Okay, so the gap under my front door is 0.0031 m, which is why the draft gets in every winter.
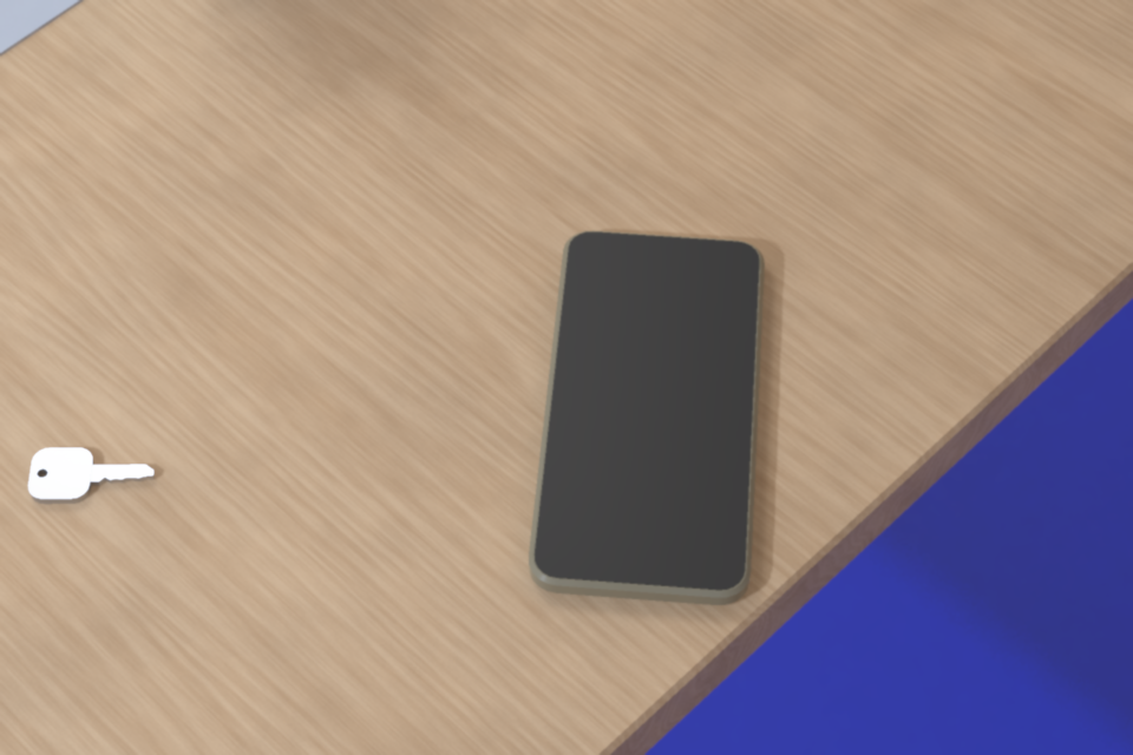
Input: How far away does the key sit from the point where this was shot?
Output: 0.784 m
